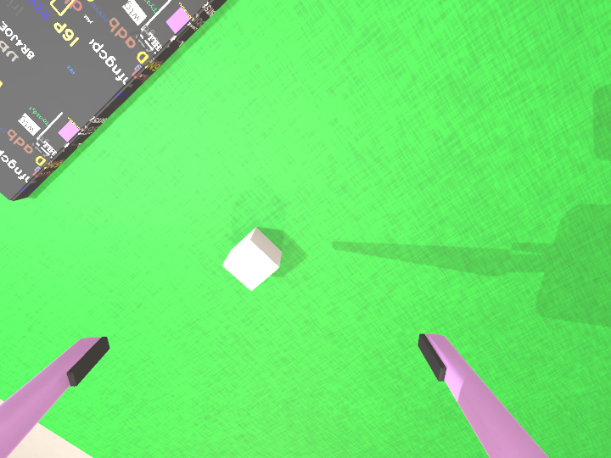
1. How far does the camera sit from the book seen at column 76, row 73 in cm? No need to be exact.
15
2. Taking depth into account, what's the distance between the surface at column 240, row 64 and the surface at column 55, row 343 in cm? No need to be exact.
25
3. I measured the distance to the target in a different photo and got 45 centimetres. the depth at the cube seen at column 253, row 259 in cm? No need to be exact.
17
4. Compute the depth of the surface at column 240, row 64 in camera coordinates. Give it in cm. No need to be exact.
16
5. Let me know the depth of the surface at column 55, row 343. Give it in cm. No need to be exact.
22
